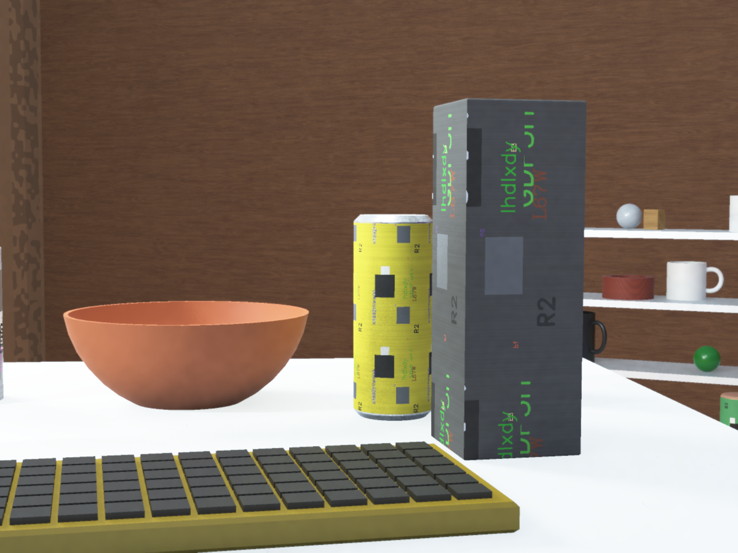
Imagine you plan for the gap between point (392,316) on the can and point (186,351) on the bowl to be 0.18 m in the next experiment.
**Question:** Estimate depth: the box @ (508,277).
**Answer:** 0.676 m

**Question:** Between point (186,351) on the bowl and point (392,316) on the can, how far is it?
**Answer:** 0.135 m

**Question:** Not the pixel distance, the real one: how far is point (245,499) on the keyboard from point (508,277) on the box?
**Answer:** 0.222 m

